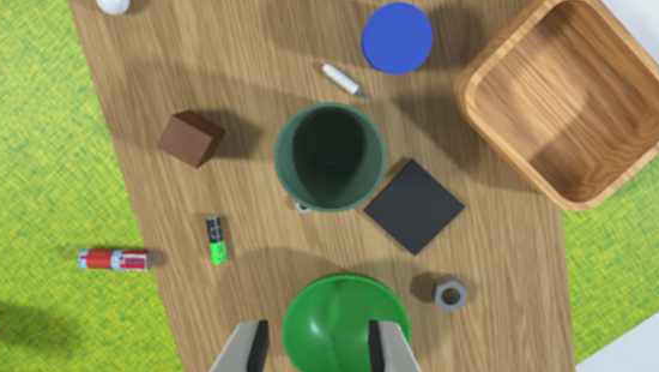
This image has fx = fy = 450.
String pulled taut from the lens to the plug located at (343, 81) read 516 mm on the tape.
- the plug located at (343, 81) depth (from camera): 516 mm
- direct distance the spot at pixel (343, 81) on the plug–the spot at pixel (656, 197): 409 mm
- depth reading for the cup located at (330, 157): 547 mm
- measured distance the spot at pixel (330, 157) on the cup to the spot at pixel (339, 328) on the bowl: 231 mm
